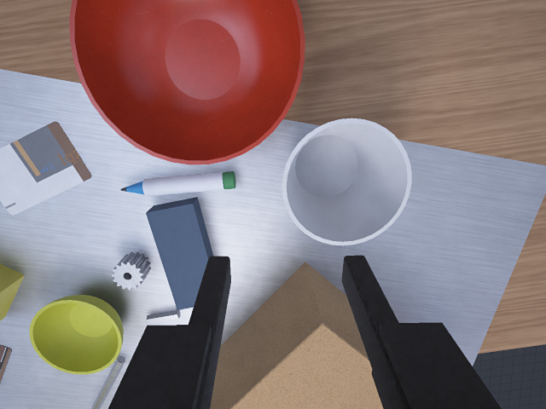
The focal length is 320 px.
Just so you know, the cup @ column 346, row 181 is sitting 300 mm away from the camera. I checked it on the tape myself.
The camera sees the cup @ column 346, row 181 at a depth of 300 mm.
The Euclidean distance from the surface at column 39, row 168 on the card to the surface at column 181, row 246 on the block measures 144 mm.
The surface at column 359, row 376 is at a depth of 248 mm.
